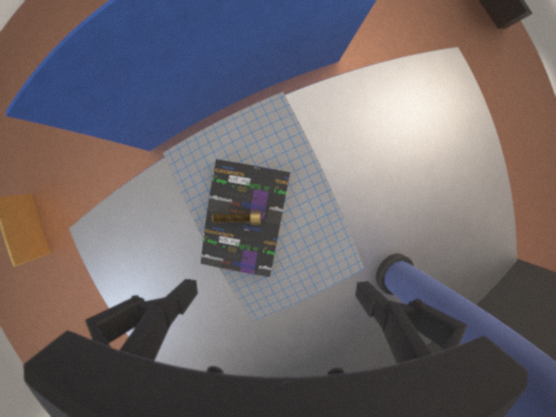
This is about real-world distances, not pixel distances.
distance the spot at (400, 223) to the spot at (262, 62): 80.1 cm
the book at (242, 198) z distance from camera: 39.5 cm
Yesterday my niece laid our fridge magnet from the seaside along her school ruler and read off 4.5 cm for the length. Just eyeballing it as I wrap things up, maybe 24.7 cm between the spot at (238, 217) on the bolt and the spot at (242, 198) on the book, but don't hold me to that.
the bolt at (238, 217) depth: 37.8 cm
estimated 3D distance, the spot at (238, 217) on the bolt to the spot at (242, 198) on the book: 3.7 cm
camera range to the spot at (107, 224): 40.3 cm
